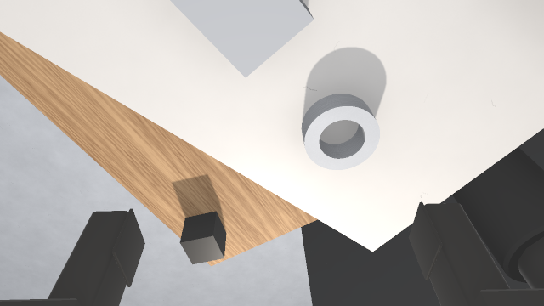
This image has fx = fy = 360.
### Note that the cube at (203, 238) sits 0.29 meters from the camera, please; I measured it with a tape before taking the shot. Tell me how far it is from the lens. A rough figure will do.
0.29 meters

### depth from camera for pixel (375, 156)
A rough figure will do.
0.28 meters

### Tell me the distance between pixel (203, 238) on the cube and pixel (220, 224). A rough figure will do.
0.03 meters

